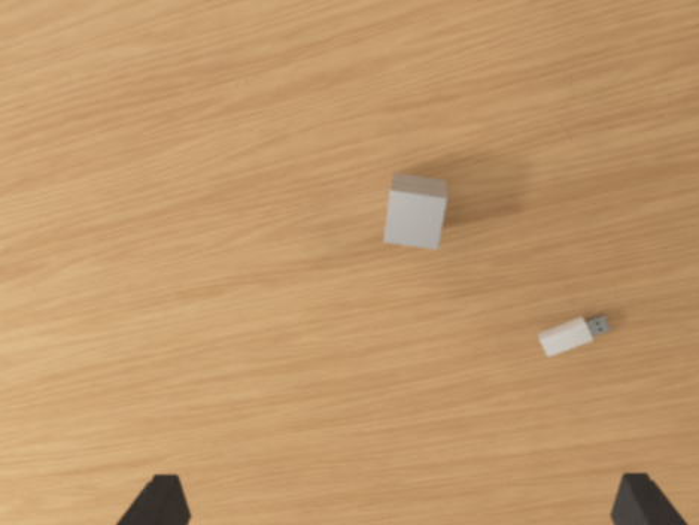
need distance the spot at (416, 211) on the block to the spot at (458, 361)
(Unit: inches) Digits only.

5.1

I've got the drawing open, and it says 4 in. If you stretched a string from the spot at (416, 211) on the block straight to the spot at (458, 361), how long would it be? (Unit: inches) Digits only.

4

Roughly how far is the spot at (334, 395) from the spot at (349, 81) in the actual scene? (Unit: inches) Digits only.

6.8

